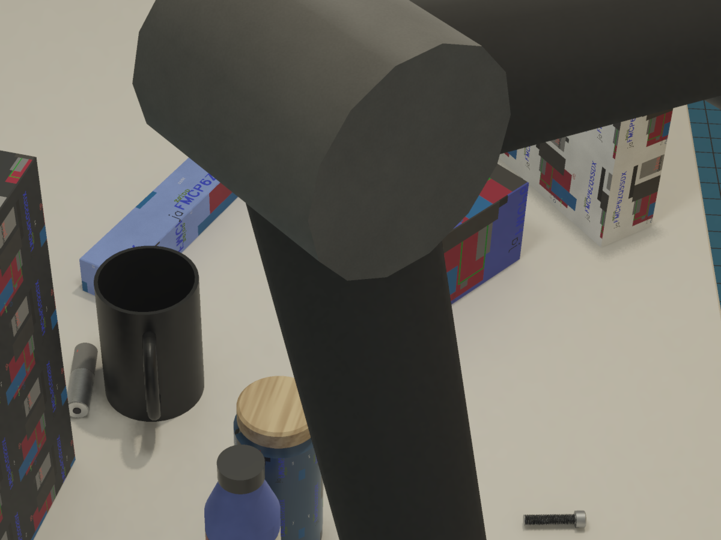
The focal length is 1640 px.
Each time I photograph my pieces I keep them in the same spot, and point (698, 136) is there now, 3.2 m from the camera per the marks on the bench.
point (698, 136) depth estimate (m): 3.2
